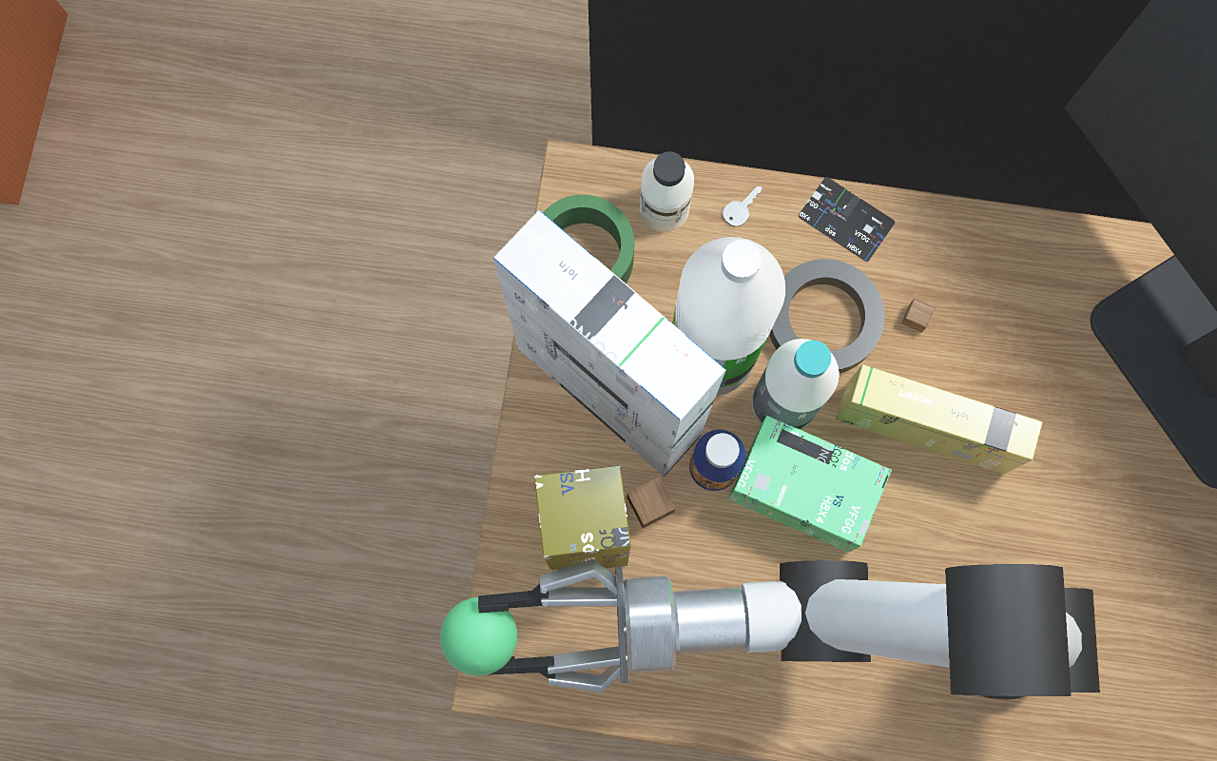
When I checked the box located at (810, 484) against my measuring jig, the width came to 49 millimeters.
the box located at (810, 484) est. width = 49 millimeters
